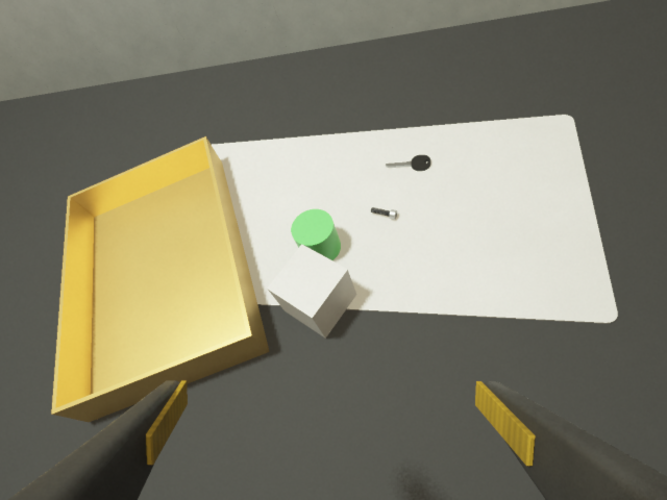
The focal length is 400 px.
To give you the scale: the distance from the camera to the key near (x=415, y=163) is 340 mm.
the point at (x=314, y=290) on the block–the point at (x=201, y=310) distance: 107 mm.
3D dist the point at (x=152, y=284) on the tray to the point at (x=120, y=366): 69 mm.
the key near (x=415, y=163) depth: 340 mm.
